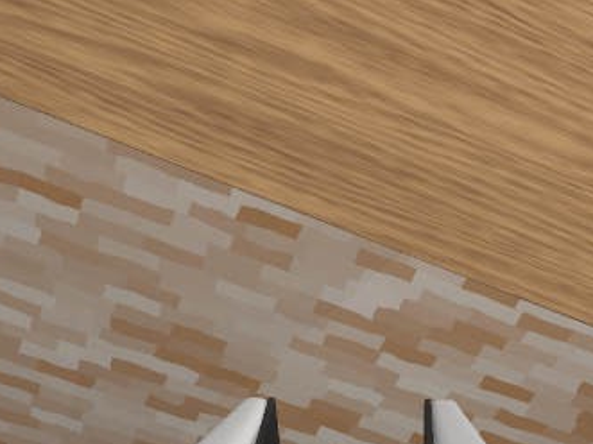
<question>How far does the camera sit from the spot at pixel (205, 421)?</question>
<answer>About 186.1 centimeters</answer>
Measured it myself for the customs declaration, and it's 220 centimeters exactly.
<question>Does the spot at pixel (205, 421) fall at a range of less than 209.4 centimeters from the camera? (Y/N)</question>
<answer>N</answer>
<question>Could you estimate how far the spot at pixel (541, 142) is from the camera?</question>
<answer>About 48.3 centimeters</answer>
